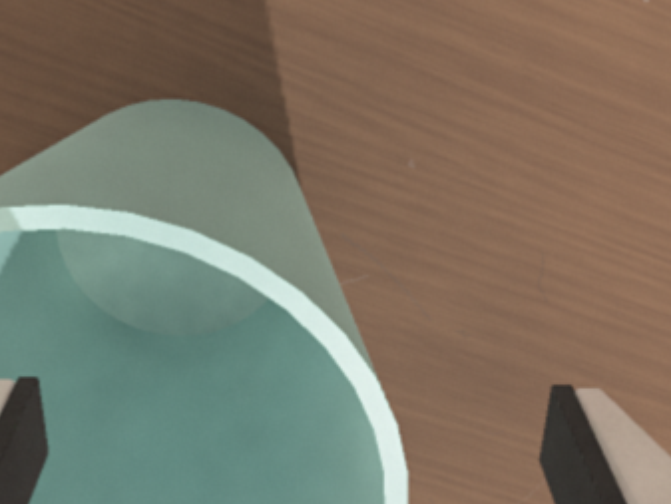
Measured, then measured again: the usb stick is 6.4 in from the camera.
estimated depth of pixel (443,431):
9.3 in
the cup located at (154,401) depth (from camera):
7.7 in
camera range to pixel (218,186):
5.1 in
